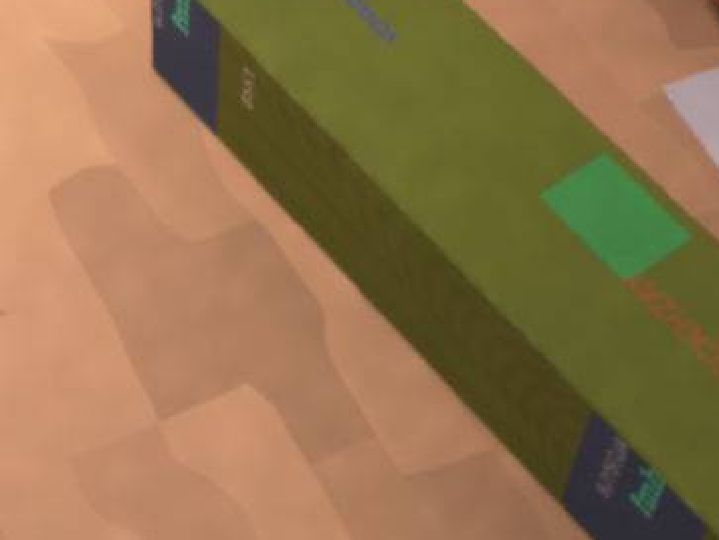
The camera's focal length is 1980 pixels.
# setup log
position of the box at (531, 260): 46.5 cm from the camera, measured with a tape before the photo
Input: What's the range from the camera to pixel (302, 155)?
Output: 50.1 cm
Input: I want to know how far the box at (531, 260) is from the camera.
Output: 46.5 cm
